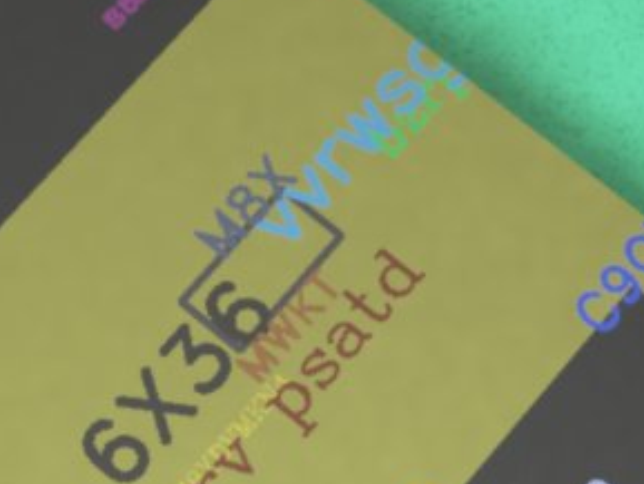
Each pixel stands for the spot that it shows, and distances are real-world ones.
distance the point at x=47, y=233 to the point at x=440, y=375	8 cm
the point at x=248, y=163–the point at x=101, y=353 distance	4 cm
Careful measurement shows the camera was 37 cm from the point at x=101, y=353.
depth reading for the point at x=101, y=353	37 cm
